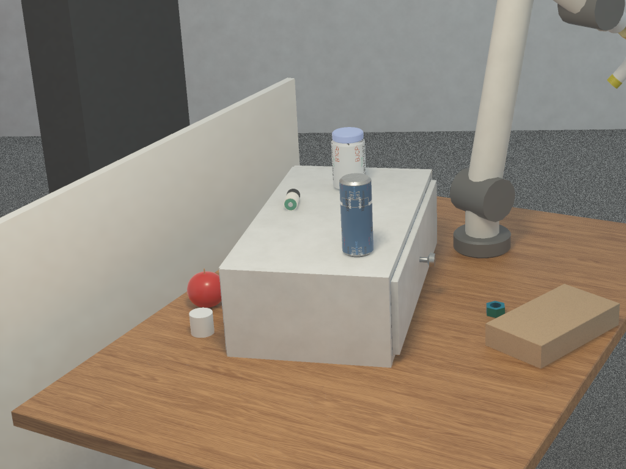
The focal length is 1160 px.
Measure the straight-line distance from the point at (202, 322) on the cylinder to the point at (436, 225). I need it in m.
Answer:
Just about 0.56 m.
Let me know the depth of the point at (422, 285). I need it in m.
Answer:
Looks like 2.18 m.
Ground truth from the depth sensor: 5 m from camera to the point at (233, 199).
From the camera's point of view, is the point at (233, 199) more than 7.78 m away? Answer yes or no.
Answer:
No
